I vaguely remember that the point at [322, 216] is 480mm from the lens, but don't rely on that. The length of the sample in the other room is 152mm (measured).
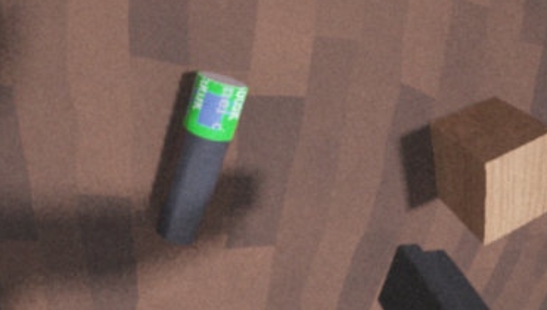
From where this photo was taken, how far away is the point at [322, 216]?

192mm.

